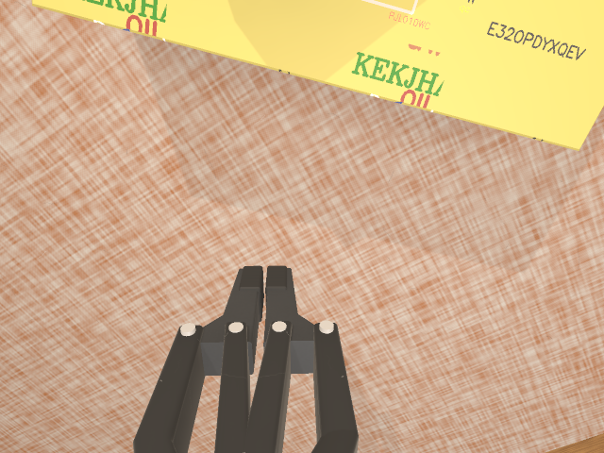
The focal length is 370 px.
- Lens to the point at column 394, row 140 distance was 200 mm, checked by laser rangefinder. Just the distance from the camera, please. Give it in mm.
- 200 mm
